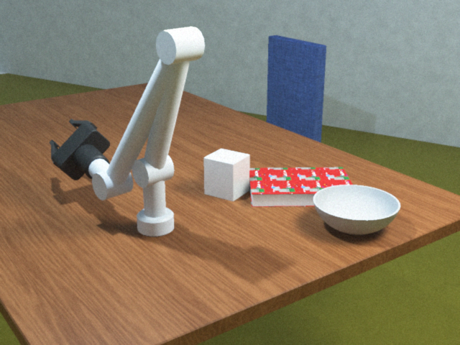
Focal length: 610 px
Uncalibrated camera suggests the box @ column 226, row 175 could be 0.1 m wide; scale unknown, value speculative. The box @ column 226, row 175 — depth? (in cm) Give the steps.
Real size: about 9.8 cm
Edge pixels: (204, 174), (249, 175)
Apparent size = sqrt((249 - 204)^2 + (175 - 174)^2) = 45 px
Distance = focal length * real size / apparent size = 610 * 9.8 / 45 = 132.8 cm
